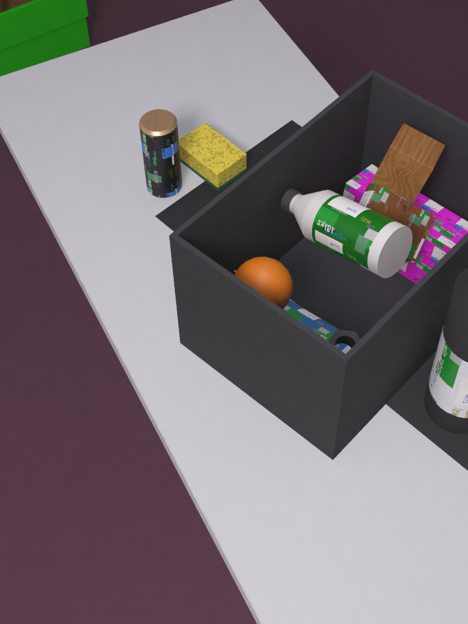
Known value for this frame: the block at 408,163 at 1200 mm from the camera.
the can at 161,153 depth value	1366 mm
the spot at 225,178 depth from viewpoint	1442 mm
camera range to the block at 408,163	1200 mm
